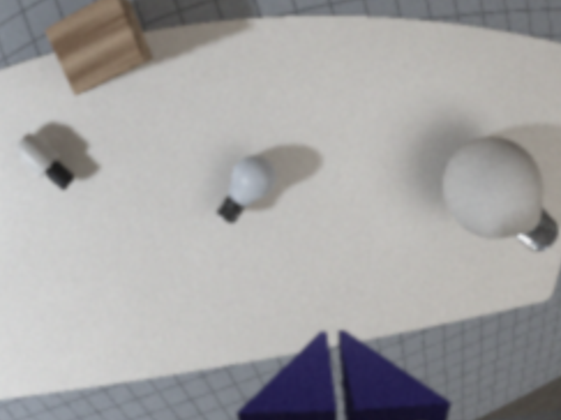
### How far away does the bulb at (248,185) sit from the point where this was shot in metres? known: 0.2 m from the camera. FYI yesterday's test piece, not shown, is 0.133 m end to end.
0.2

